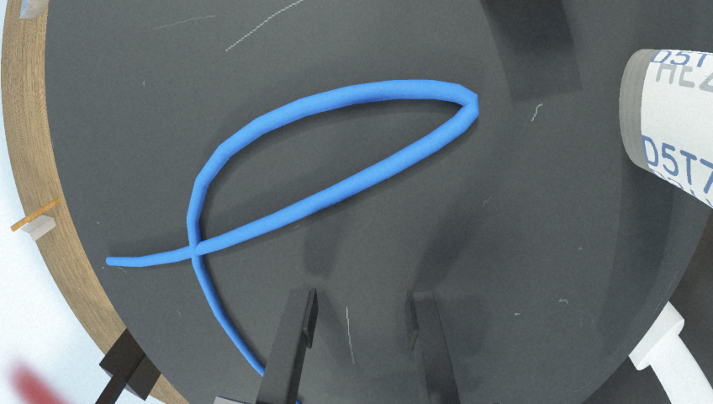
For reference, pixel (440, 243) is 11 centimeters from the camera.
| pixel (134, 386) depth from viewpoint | 117 centimeters |
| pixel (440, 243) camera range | 11 centimeters |
